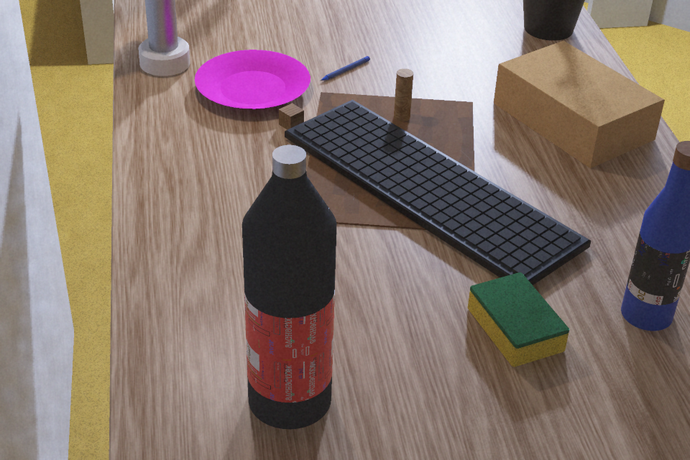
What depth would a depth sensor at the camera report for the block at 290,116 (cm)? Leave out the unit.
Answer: 155.6
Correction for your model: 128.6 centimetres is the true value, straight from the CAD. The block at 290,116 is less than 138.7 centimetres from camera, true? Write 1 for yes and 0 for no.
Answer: 1
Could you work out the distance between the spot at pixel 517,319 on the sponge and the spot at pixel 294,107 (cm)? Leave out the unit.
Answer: 42.7
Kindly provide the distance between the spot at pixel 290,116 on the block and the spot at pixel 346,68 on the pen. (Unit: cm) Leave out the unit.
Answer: 15.6
